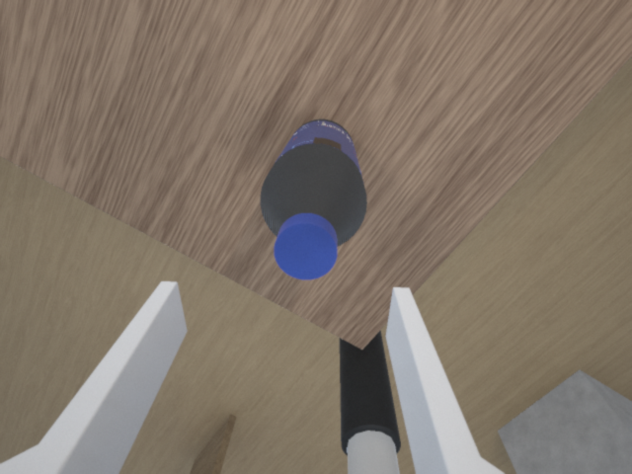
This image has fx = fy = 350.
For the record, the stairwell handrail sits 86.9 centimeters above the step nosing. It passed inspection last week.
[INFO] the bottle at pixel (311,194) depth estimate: 18.8 centimeters
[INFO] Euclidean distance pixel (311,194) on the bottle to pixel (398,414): 176.8 centimeters
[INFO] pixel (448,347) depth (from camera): 149 centimeters
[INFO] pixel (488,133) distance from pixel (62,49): 41.9 centimeters
